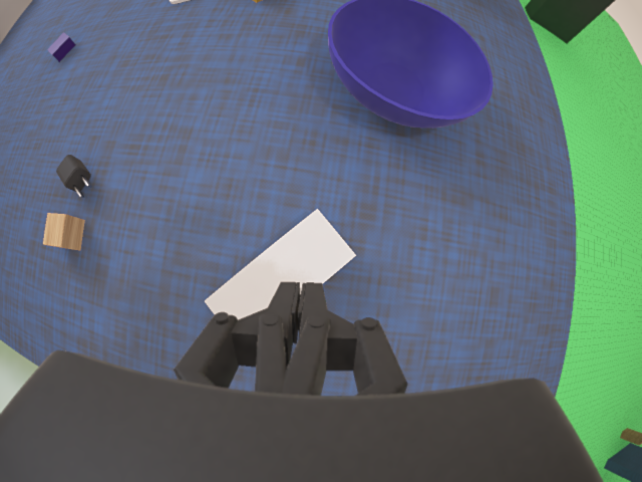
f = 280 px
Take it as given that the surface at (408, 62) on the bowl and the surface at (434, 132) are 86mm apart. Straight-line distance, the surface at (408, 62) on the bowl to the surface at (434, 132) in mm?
86
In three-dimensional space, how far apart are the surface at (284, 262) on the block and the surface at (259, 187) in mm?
75
